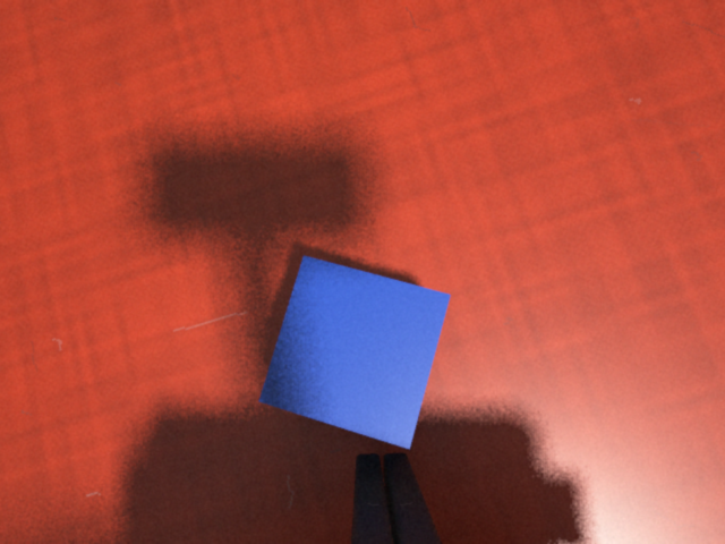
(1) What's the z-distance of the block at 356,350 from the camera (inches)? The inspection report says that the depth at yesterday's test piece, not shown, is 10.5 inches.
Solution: 5.4 inches.
